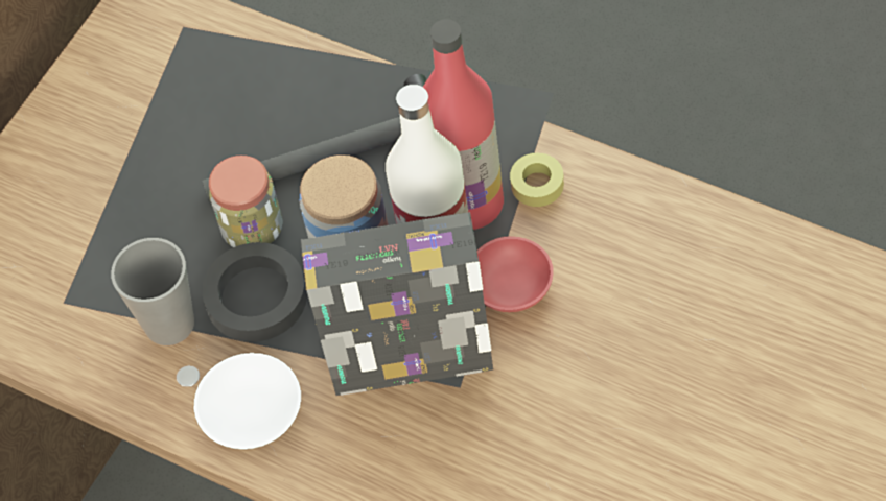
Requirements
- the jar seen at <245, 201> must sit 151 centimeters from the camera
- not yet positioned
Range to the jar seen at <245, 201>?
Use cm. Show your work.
Actual span ≈ 6.6 cm
Edges: (214, 210), (274, 193)
Apparent span = √((274 - 214)² + (210 - 193)²) = 62 px
Focal length ≈ 2120 px
Depth = focal length · actual span / apparent span = 2120 · 6.6 / 62 = 225.7 cm
